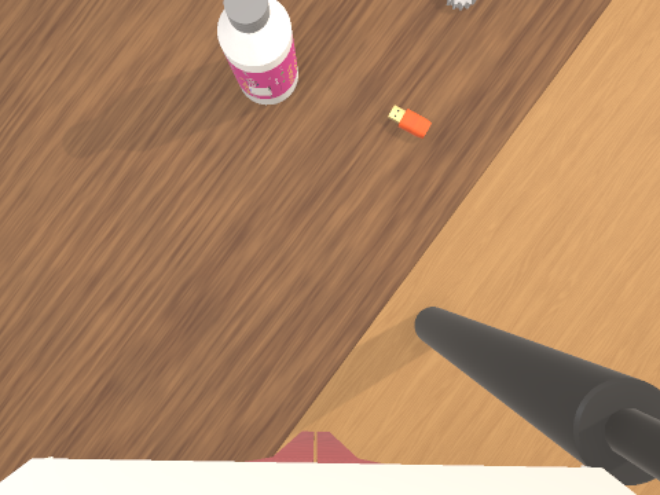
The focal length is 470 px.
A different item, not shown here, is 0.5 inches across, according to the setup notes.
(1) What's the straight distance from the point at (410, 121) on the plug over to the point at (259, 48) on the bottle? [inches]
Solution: 6 inches.
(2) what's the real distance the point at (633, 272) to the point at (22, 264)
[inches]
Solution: 48.9 inches.
